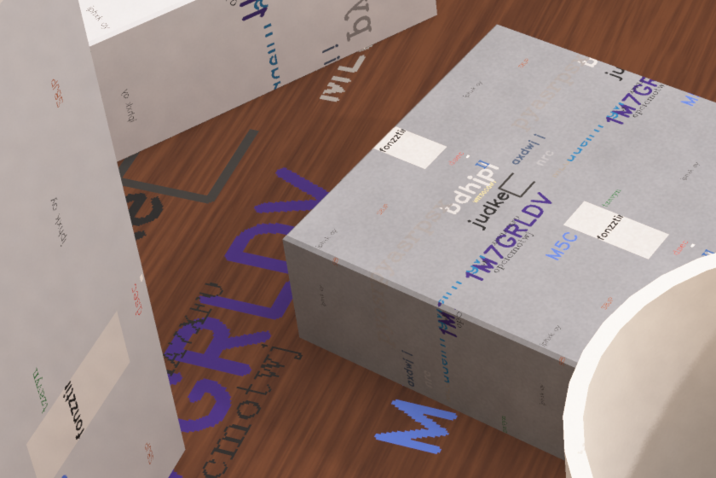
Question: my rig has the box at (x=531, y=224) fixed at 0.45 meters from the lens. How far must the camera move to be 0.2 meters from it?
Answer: 0.25 meters

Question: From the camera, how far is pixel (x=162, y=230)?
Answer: Approximately 0.507 meters

